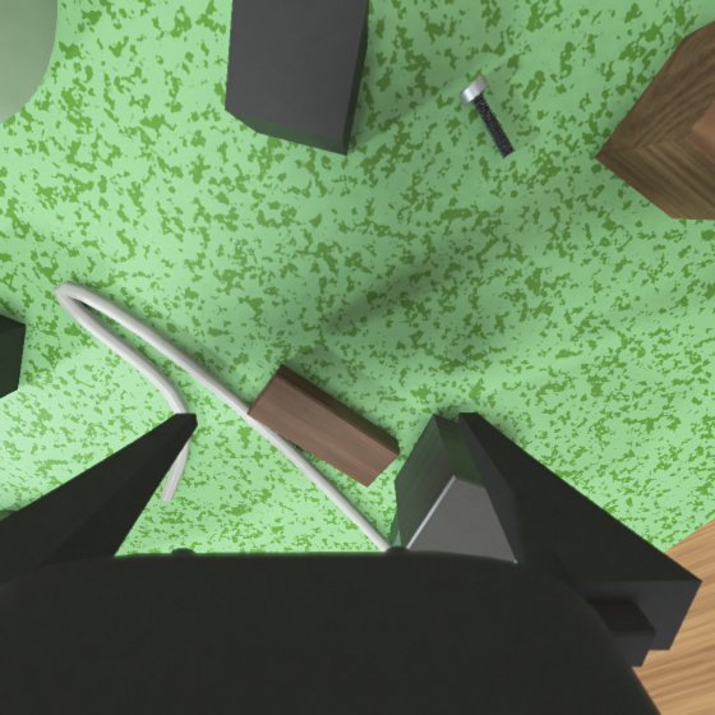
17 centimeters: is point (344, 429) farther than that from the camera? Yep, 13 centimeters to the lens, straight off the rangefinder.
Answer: Nope.
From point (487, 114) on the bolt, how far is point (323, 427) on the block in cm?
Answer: 11 centimeters.
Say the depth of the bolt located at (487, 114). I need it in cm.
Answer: 10 centimeters.
